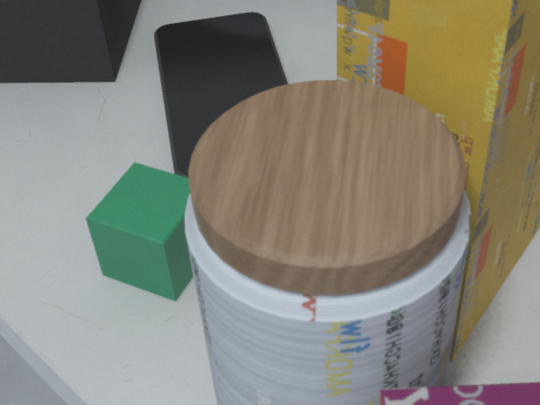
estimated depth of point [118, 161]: 0.45 m
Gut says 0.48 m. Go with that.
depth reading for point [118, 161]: 0.45 m
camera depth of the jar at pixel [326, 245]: 0.21 m
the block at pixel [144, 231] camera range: 0.35 m
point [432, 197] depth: 0.22 m
